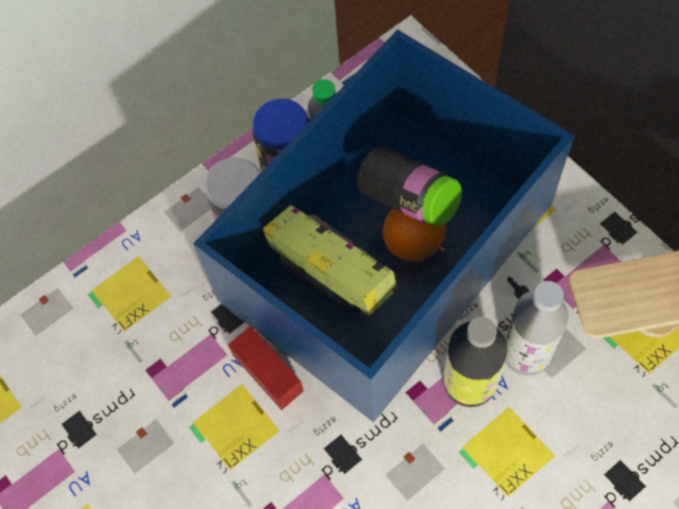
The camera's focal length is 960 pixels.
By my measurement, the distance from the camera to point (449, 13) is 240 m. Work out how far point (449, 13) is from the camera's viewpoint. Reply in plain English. Roughly 243.5 cm. The 240 m figure must have the wrong number or unit.
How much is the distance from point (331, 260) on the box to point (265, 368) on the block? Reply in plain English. Approximately 16.1 cm.
